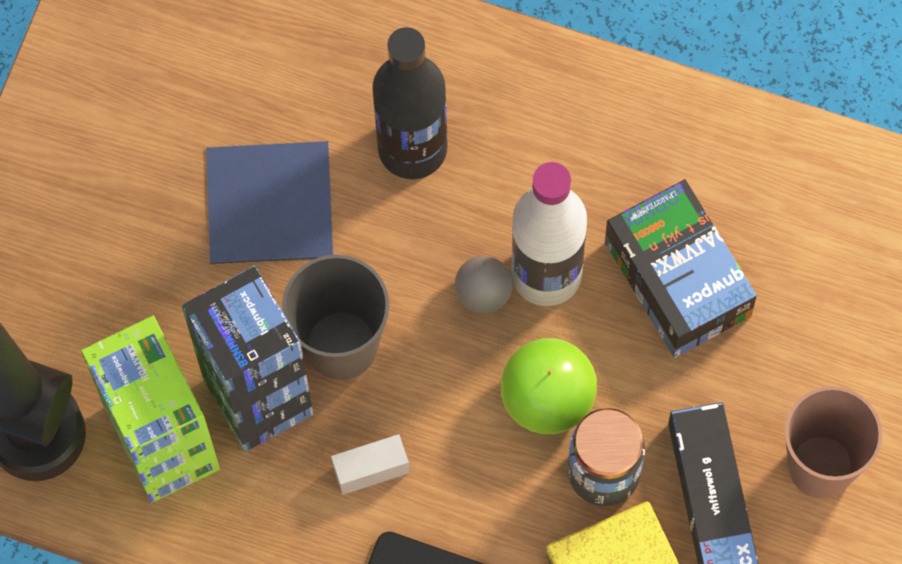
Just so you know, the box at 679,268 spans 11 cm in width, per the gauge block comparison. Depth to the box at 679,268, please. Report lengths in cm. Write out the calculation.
Real size = 11.0 cm (your figure)
Edge pixels: (635, 294), (723, 241)
Apparent size = √((723 − 635)² + (294 − 241)²) = 103 px
Focal length ≈ 3290 px
Depth = focal length × real size ÷ apparent size = 3290 × 11.0 ÷ 103 = 351.4 cm
